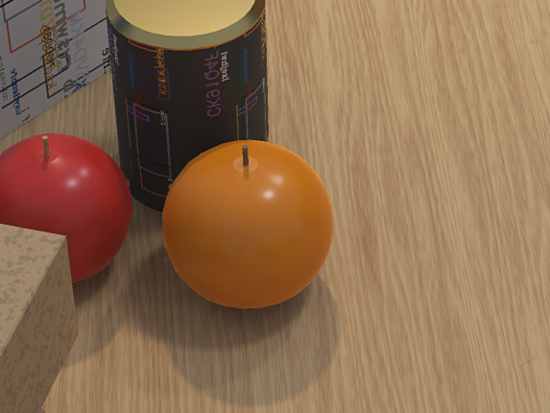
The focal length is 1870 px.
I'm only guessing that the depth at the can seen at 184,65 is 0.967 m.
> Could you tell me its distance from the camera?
~0.847 m
